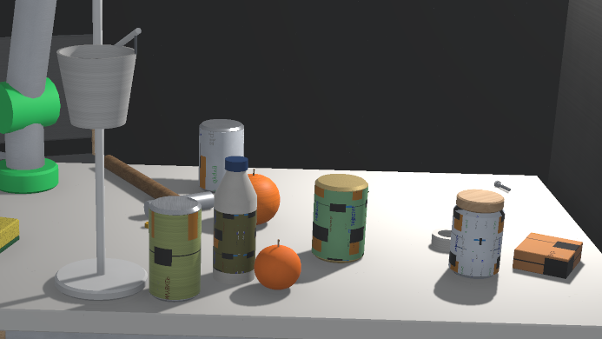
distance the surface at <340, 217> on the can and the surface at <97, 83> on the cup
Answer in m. About 0.44 m apart.
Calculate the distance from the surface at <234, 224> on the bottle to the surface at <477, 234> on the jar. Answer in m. I get 0.32 m.
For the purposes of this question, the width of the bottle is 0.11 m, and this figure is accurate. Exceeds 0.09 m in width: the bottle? Yes
